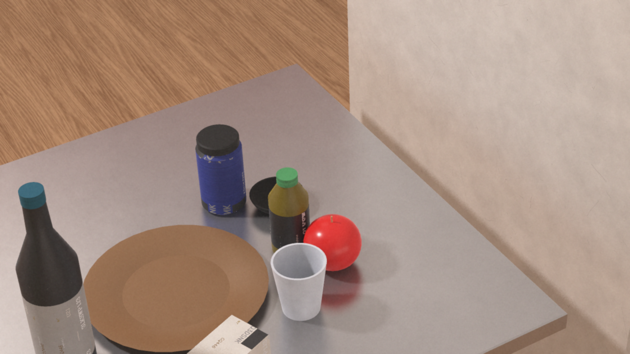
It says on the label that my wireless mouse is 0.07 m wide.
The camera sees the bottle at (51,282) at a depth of 1.56 m.
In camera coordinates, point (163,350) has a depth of 1.71 m.
